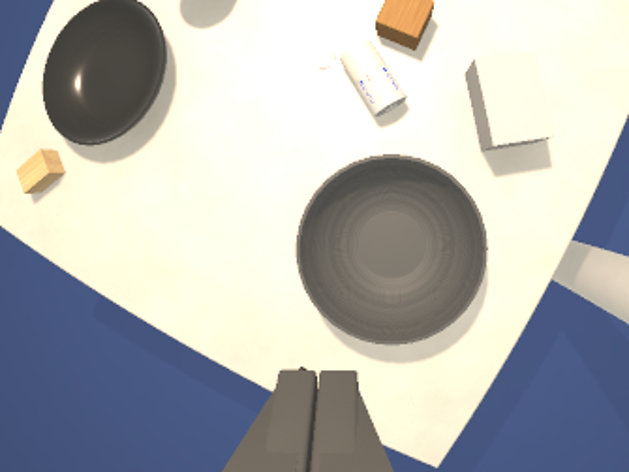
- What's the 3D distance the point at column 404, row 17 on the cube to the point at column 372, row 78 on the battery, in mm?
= 60
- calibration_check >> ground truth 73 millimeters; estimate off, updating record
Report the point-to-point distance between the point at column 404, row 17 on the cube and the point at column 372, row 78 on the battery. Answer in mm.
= 73
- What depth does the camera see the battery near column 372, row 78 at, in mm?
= 465
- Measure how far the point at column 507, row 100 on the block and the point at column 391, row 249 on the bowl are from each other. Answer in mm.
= 202
